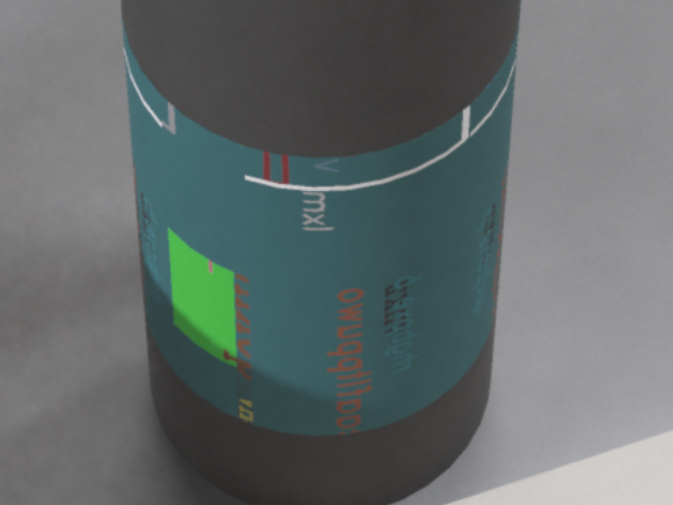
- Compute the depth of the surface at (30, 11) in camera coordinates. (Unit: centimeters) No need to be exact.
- 96 cm.
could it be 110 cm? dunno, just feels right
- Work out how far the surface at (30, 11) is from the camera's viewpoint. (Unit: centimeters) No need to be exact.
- 96 cm.
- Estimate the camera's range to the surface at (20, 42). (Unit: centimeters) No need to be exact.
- 96 cm.
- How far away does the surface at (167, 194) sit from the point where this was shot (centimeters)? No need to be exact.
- 79 cm.
